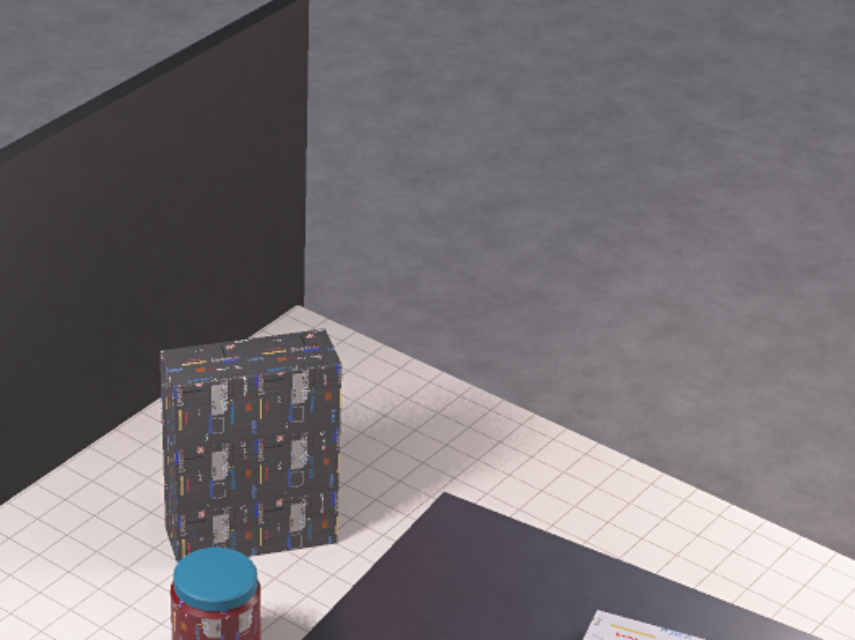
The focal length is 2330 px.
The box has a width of 0.17 meters.
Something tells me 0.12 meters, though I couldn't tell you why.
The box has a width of 0.17 meters.
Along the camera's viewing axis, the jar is 2.08 meters out.
